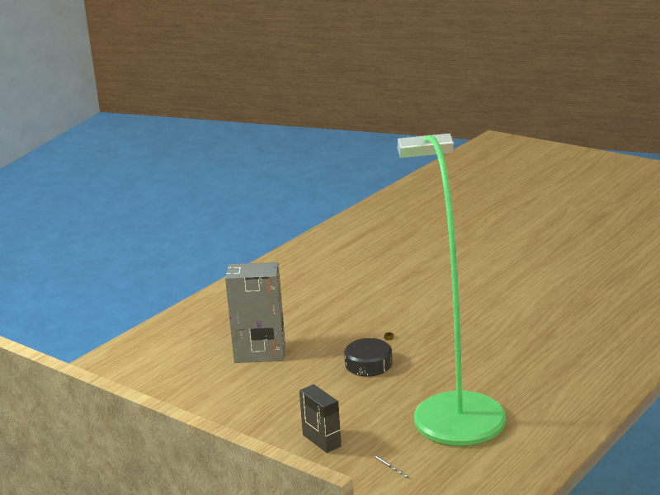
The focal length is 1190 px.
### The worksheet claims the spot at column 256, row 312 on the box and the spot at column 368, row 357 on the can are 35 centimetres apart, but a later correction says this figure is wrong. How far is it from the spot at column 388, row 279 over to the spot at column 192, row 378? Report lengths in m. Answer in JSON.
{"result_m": 0.51}

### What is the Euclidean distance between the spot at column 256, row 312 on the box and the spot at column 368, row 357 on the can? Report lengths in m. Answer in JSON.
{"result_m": 0.22}

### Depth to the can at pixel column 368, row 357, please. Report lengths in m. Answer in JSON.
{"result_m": 2.09}

